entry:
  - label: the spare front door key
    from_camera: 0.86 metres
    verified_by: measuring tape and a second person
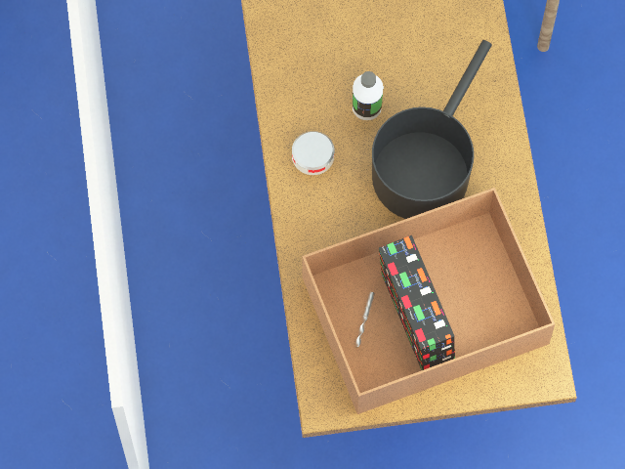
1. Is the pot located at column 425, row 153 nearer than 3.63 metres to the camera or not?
Nope
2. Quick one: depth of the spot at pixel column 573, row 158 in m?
The spot at pixel column 573, row 158 sits about 5.34 metres away.
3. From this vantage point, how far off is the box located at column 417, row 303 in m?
Roughly 4.37 metres.
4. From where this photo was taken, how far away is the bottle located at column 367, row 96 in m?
Its depth is about 4.59 metres.
